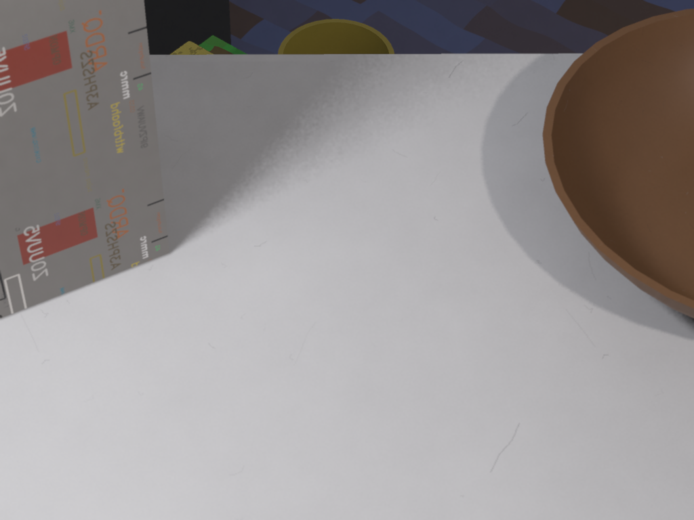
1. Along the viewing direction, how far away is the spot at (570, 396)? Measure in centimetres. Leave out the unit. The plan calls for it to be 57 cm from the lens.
48.5
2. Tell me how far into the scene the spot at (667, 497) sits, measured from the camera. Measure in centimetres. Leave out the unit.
46
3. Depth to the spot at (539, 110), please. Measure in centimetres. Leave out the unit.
57.4
